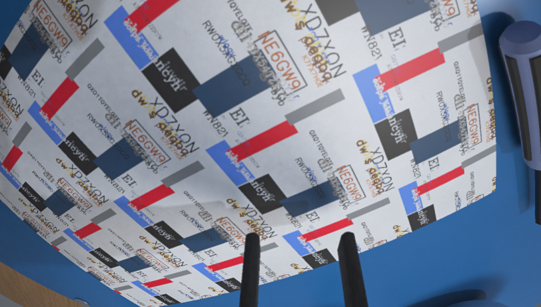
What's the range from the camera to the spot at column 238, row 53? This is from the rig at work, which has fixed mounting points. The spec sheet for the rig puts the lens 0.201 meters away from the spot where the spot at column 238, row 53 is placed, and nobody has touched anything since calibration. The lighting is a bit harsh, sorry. 0.201 meters
